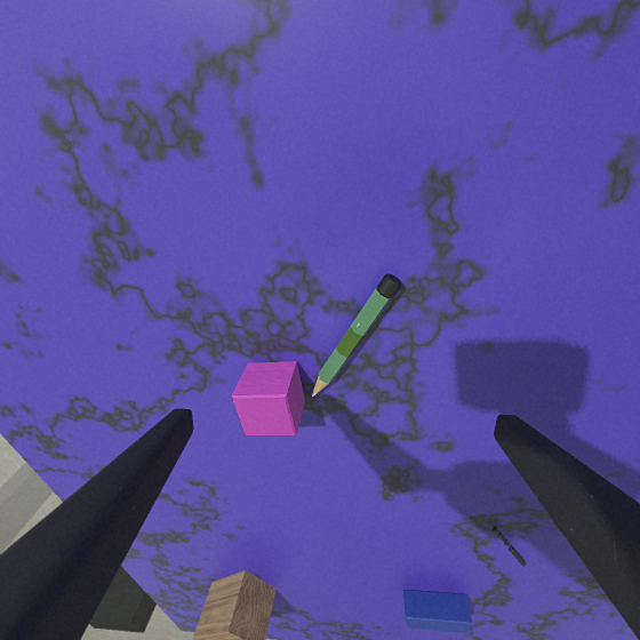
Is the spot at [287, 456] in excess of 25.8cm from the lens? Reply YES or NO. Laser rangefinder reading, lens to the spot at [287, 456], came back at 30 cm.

YES

